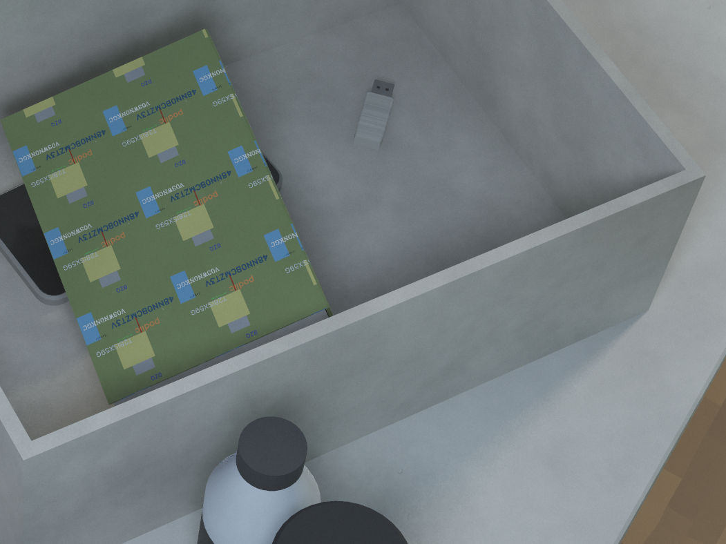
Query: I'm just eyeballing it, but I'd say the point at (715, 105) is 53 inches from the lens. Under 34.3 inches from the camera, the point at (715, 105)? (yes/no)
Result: no
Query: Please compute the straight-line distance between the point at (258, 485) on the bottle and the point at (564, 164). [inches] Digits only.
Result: 13.6
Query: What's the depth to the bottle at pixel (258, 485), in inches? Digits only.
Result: 35.8
